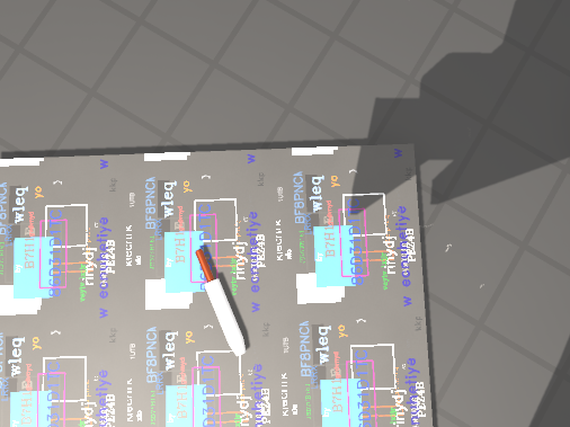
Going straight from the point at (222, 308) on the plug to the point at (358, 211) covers 3 inches.
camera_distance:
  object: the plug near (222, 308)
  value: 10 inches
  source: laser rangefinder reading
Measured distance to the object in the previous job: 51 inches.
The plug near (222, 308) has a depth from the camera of 10 inches.
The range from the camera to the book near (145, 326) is 10 inches.
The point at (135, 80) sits 12 inches from the camera.
